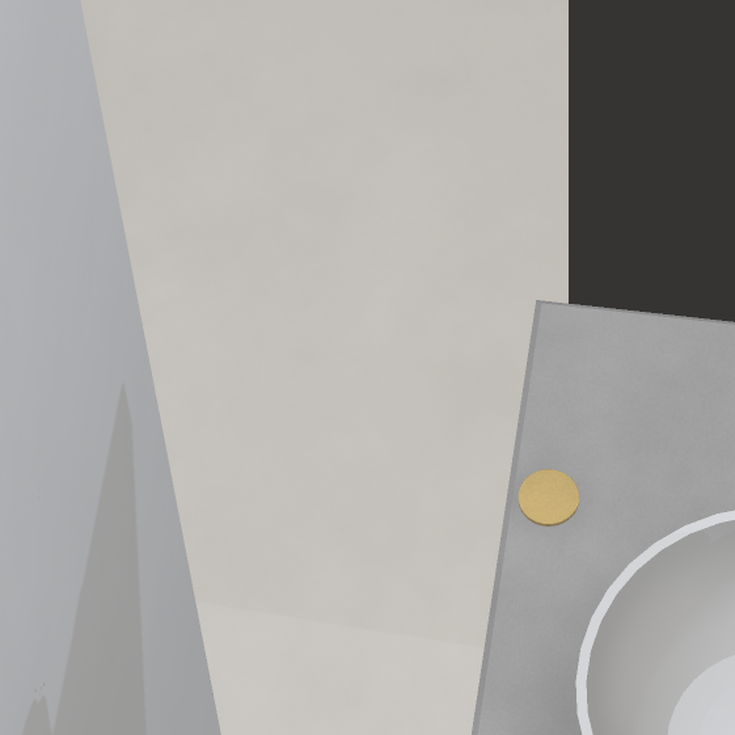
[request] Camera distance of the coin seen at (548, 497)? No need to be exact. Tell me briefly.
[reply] 128 centimetres from the camera.
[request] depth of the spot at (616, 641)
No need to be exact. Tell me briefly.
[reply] 123 centimetres, roughly.
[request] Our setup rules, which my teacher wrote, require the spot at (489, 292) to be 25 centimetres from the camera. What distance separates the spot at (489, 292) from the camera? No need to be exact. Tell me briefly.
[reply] I'd estimate 206 centimetres.
